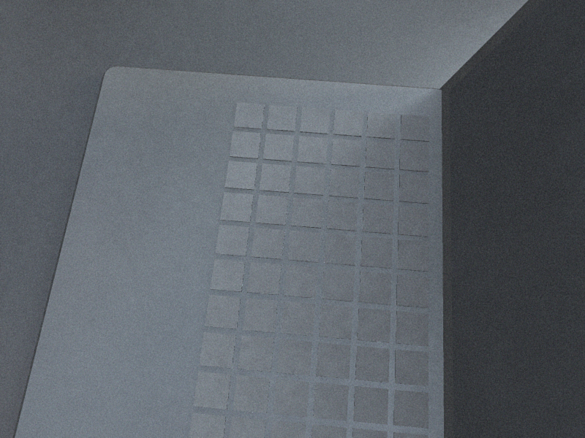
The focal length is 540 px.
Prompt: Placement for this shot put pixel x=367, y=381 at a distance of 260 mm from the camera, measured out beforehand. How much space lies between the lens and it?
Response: 260 mm

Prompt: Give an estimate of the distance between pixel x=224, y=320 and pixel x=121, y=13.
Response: 216 mm

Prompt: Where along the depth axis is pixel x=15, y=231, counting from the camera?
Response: 300 mm

